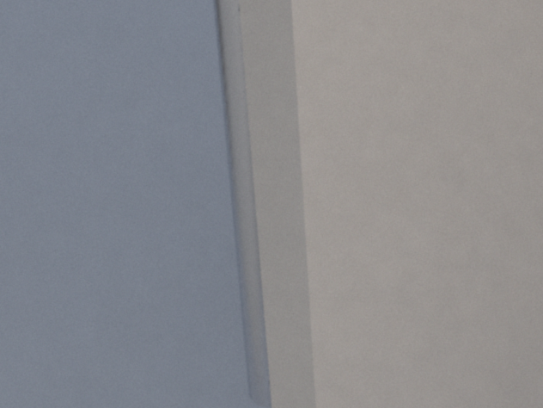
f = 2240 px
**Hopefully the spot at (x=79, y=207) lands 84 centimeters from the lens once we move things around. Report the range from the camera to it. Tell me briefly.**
Along the camera's viewing axis, the spot at (x=79, y=207) is 77.4 centimeters out.

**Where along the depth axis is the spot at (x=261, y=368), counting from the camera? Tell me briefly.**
The range from the camera to the spot at (x=261, y=368) is 55.6 centimeters.

